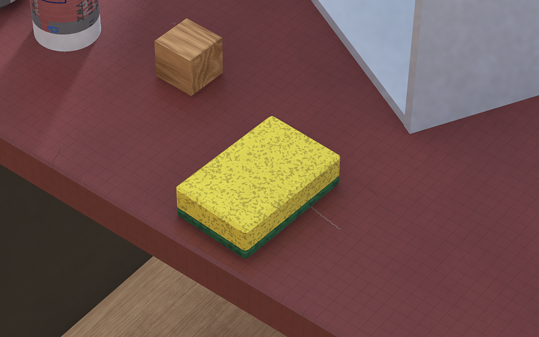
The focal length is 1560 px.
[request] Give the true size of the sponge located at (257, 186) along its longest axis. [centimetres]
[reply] about 9.2 cm
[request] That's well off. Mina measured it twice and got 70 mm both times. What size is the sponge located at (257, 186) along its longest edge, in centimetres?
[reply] 7 cm
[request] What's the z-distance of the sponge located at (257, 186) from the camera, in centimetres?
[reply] about 72 cm
